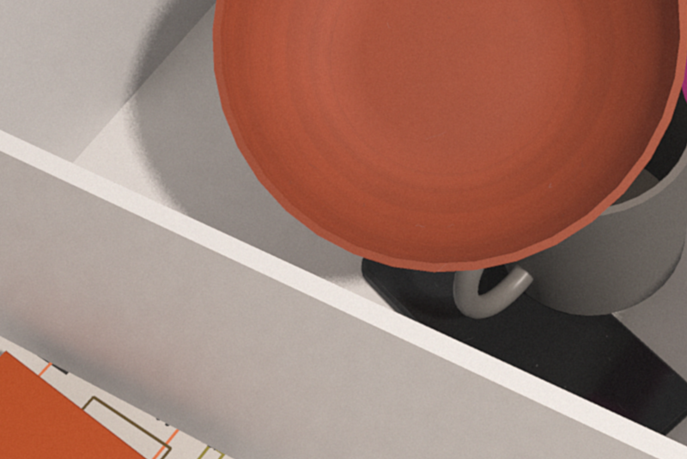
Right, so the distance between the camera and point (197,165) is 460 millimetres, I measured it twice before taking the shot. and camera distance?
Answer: 460 millimetres
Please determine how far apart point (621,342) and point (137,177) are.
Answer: ~224 millimetres
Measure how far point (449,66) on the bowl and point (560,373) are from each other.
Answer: ~129 millimetres
